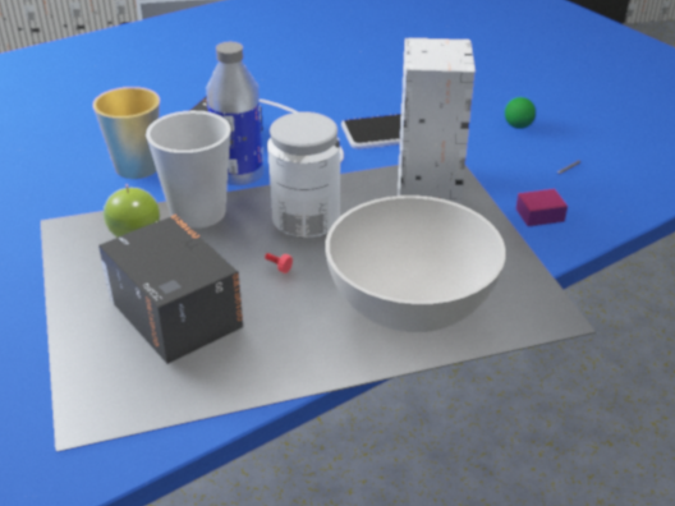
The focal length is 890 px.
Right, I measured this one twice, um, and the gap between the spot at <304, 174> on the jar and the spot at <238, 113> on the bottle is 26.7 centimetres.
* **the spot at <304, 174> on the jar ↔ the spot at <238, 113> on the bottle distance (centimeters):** 26.7
